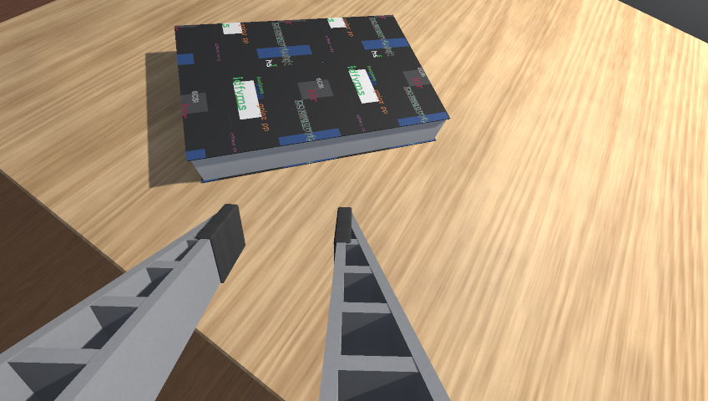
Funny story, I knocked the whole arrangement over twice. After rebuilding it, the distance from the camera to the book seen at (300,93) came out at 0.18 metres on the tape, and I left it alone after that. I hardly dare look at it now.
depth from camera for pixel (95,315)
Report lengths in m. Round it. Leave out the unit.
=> 0.04
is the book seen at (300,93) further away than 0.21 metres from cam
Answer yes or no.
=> No
